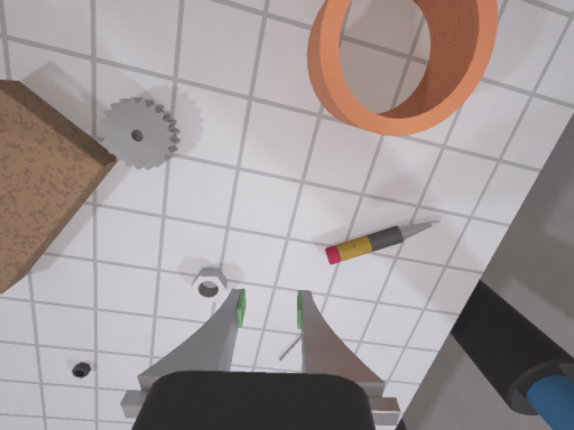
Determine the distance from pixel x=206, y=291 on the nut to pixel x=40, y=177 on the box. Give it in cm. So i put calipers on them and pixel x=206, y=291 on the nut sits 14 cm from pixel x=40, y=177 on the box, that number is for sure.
From what you told me, 14 cm.

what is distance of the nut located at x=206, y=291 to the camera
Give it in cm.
Depth: 24.5 cm.

